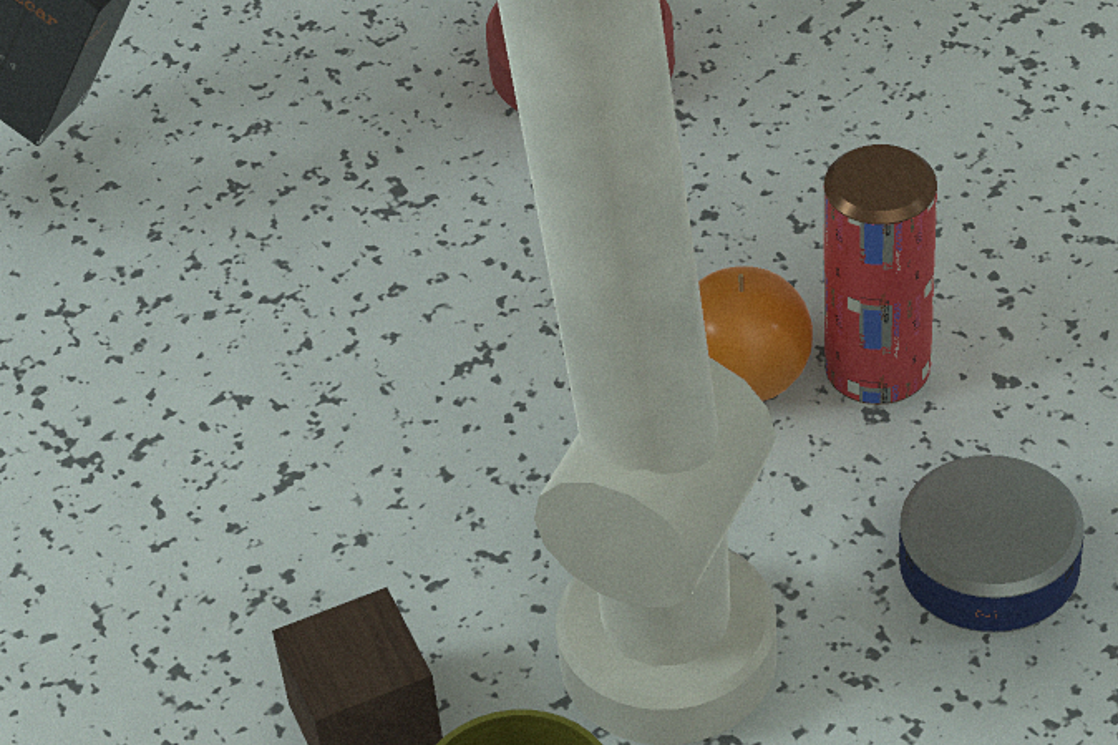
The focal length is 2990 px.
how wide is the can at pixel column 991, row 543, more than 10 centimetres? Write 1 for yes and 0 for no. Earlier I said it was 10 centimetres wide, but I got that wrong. 0
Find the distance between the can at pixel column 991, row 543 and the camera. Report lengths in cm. 137 centimetres
